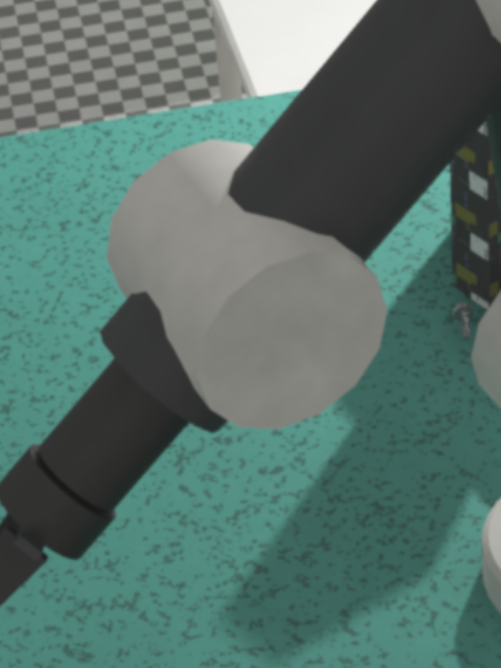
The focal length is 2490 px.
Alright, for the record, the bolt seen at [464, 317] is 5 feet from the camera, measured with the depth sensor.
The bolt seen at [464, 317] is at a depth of 5 feet.
